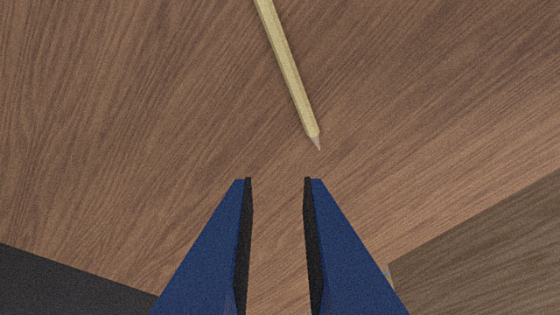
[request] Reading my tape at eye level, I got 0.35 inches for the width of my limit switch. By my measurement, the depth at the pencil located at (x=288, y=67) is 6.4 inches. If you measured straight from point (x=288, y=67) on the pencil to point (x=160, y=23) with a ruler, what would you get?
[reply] 2.7 inches.
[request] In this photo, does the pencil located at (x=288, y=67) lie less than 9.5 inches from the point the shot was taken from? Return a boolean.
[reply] True
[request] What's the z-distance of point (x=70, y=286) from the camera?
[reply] 18.8 inches.
